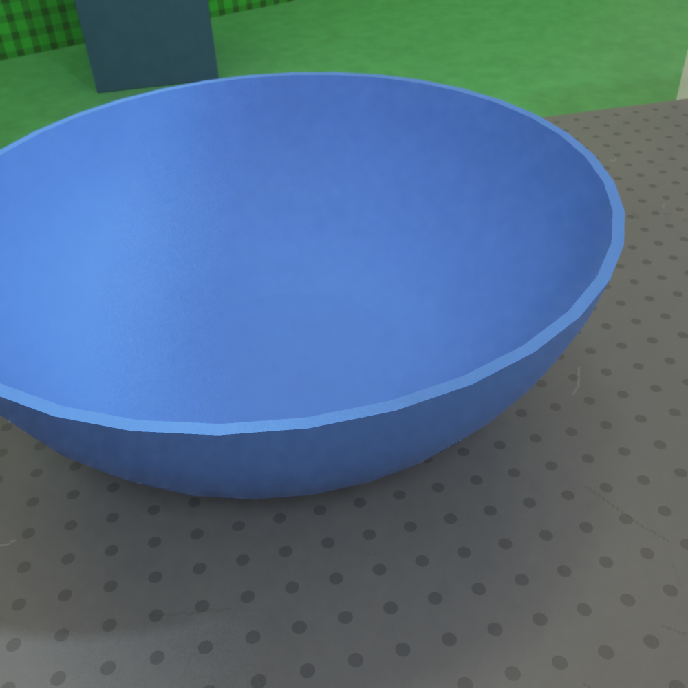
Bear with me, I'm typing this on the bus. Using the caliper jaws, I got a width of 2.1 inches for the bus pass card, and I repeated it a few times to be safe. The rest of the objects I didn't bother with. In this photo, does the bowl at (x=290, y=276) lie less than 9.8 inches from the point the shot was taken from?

No.

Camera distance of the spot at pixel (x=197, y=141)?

Around 11.7 inches.

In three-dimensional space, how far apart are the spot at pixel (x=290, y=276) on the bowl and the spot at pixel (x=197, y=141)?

Around 2.5 inches.

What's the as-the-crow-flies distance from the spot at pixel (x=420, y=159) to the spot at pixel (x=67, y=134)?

Around 4.9 inches.

